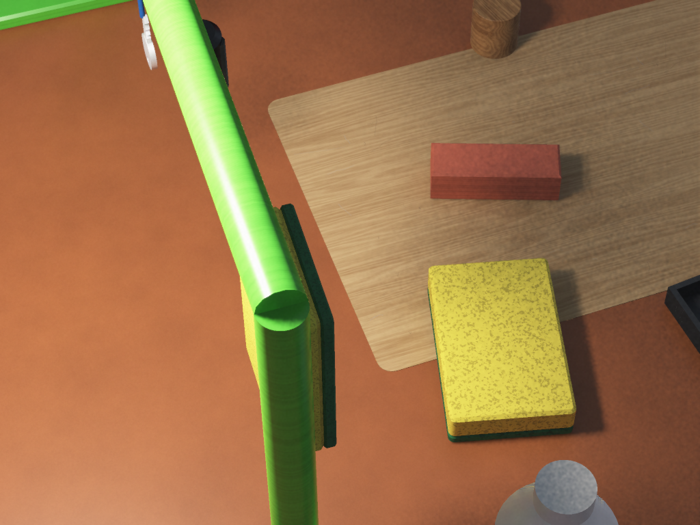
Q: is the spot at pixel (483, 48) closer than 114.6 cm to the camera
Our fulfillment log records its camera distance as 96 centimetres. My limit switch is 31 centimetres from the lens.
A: Yes.
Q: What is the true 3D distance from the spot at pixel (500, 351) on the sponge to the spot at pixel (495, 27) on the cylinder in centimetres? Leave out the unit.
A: 20.7
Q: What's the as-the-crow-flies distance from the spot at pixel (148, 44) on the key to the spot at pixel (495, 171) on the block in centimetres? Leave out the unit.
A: 20.1
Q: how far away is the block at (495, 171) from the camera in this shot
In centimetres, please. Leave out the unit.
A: 88.9
